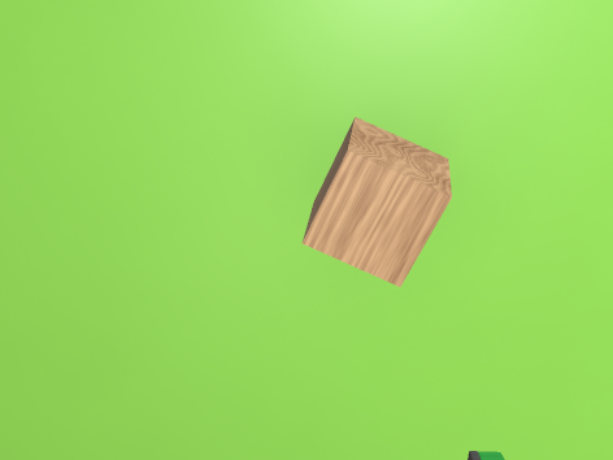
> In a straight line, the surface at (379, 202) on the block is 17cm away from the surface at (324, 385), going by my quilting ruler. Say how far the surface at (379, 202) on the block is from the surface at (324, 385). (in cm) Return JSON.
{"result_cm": 17}
